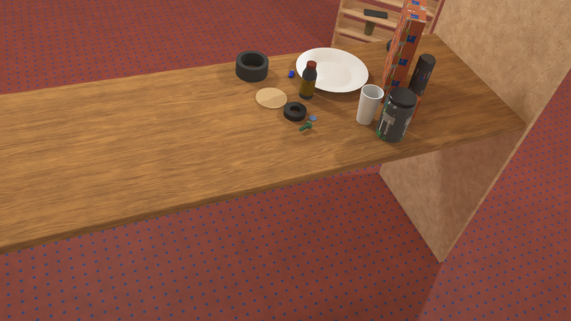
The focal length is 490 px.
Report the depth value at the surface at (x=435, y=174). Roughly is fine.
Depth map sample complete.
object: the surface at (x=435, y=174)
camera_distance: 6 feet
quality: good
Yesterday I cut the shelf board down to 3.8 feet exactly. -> 6 feet
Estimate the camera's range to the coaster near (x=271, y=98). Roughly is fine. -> 4 feet
